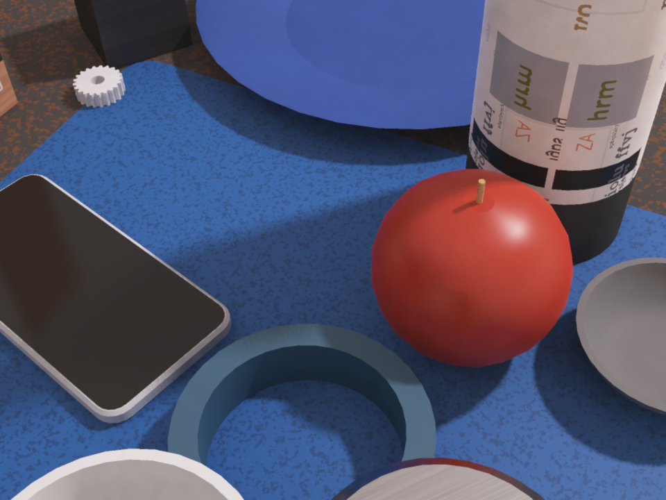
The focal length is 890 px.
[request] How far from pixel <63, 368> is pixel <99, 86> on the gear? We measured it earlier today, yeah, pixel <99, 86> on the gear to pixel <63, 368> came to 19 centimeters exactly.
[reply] 19 centimeters.
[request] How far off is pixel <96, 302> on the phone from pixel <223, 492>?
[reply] 19.2 centimeters.
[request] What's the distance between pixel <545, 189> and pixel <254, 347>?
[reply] 13.8 centimeters.
